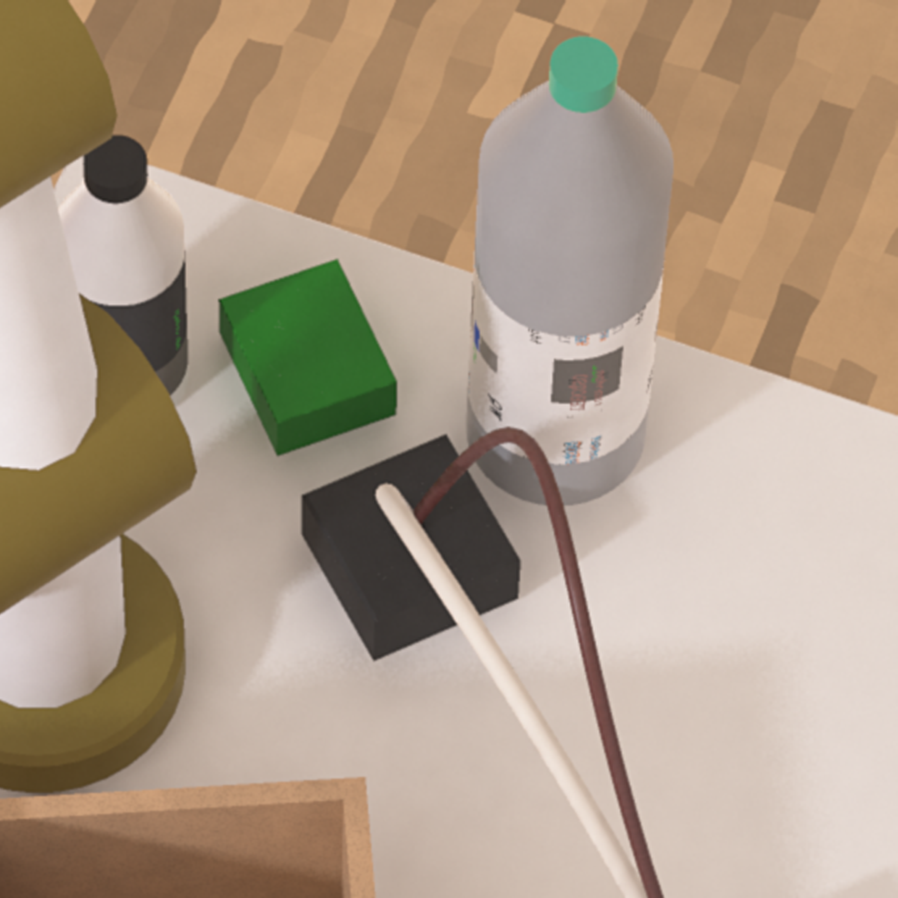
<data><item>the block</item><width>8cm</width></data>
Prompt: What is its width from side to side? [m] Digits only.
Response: 0.08

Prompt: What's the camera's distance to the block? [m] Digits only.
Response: 3.22

